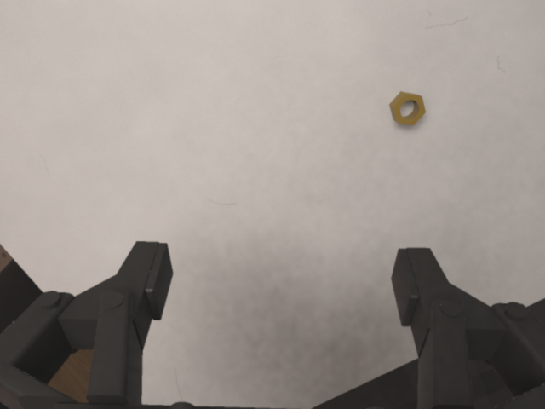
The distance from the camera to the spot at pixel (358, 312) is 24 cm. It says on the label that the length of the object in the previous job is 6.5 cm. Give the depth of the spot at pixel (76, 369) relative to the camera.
approximately 136.5 cm

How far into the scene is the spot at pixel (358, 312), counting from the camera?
24 cm

